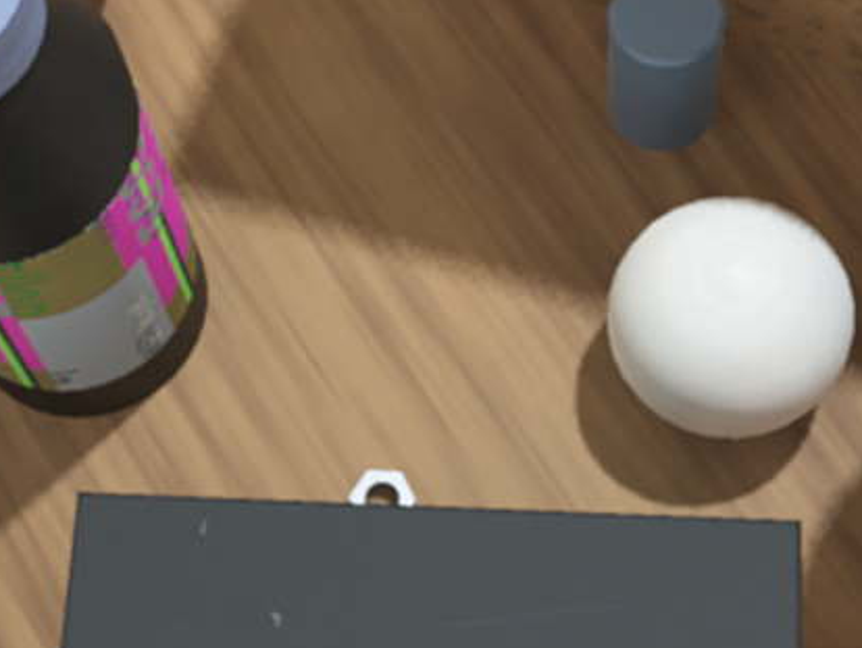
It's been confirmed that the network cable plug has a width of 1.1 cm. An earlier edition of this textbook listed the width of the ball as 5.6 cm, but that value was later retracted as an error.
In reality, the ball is 3.9 cm wide.
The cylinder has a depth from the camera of 40.1 cm.
